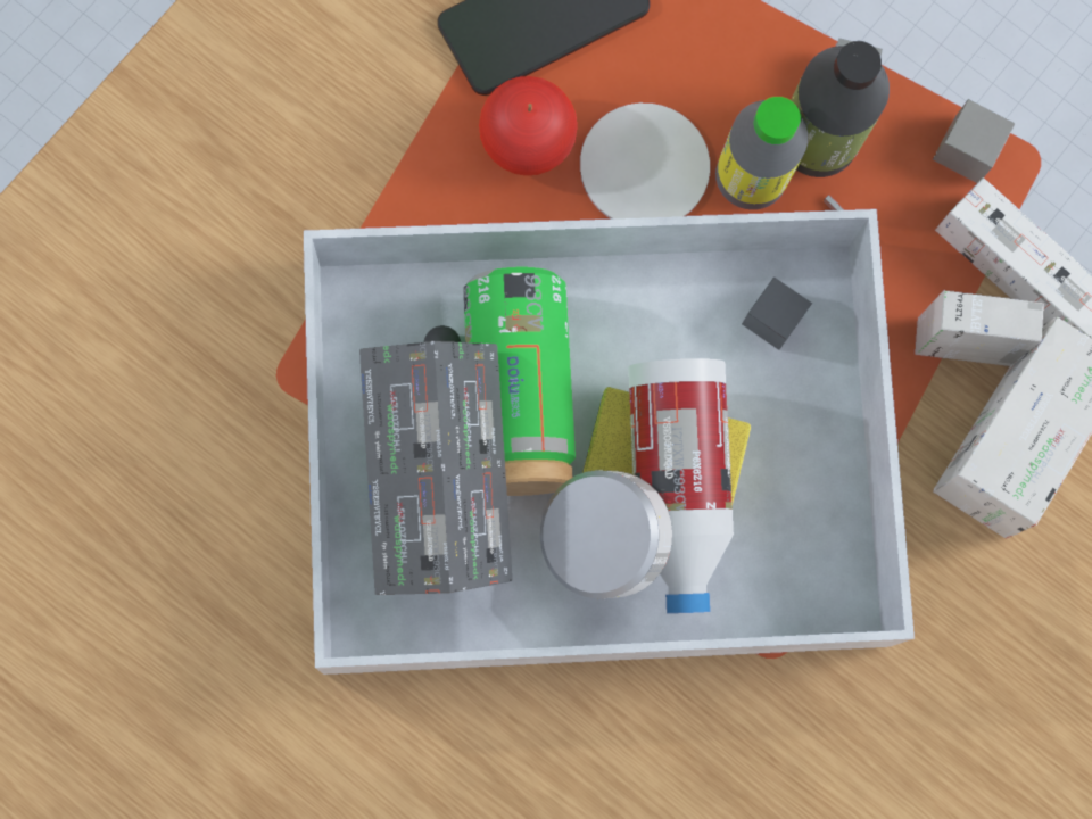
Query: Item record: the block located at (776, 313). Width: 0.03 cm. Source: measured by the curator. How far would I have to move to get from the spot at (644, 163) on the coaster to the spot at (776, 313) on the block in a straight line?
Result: 0.16 meters.
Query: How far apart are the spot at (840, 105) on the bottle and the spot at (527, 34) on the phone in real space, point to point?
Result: 0.26 meters.
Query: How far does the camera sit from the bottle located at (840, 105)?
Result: 1.29 meters.
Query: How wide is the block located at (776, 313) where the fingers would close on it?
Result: It looks closer to 0.03 meters, so I'd double-check that 0.03 cm.
